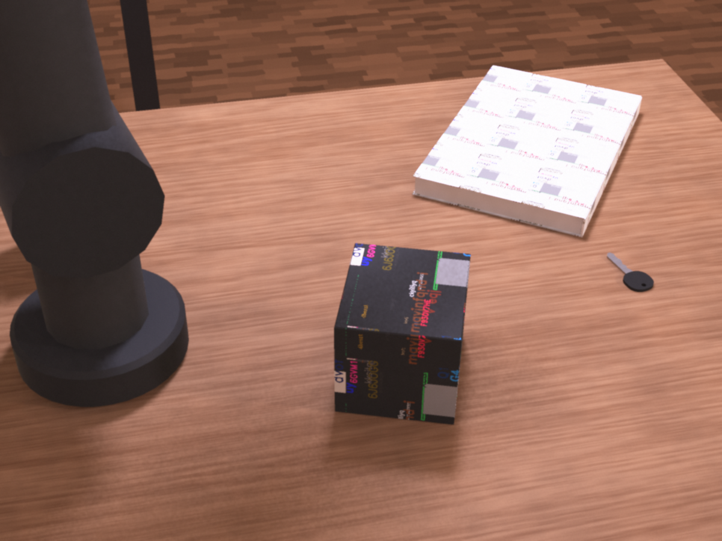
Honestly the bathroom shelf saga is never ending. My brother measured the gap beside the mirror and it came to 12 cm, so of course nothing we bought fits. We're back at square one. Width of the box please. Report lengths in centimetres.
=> Probably around 8.5 cm.
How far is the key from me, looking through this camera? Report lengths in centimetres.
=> Maybe 86.5 cm.
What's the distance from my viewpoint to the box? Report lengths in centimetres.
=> The depth is 69.1 cm.
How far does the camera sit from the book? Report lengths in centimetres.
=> Around 98.4 cm.
